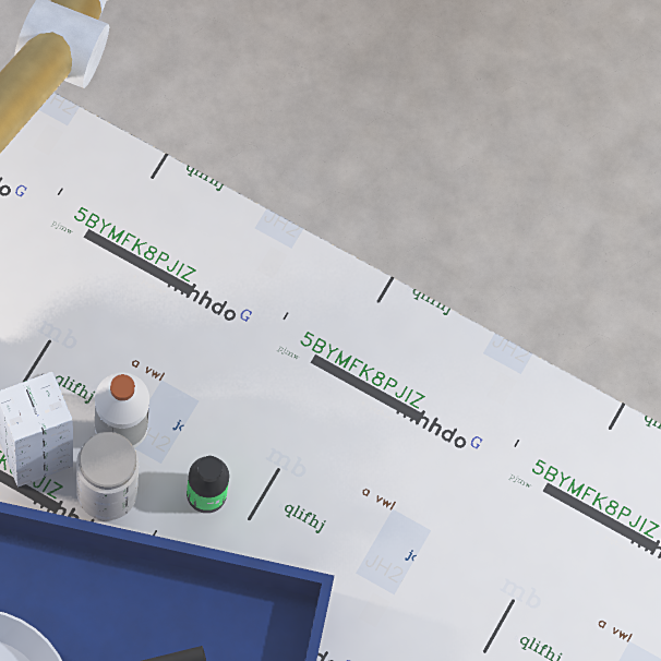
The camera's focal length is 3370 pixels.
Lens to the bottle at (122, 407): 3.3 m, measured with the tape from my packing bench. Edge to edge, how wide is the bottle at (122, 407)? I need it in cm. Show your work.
Distance from the camera = 330.0 cm (from the question)
Opposite edges: (95, 410), (147, 410)
Span in pixels = 147 - 95 = 52 px
Real span = distance from the camera * span in pixels / focal length = 330.0 * 52 / 3370 = 5.1 cm
